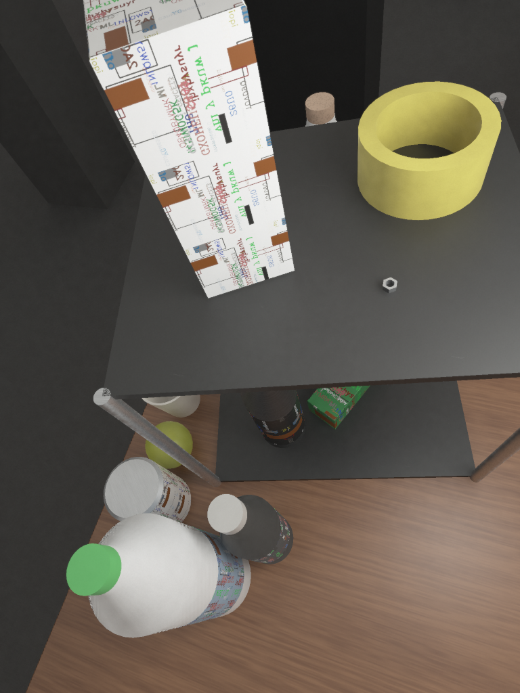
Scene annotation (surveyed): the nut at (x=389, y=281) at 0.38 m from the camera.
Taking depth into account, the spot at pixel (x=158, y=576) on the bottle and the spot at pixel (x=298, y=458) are 0.35 m apart.
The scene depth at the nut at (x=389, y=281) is 0.38 m.
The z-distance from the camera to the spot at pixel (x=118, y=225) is 2.2 m.
